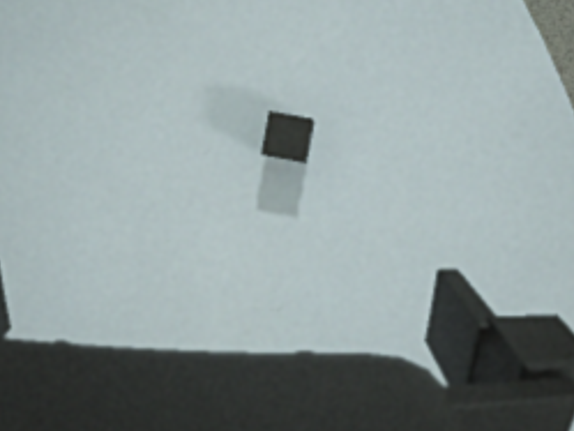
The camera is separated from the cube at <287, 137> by 397 millimeters.
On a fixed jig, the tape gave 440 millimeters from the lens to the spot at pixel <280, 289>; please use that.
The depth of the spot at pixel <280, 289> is 440 millimeters.
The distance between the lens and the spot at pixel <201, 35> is 426 millimeters.
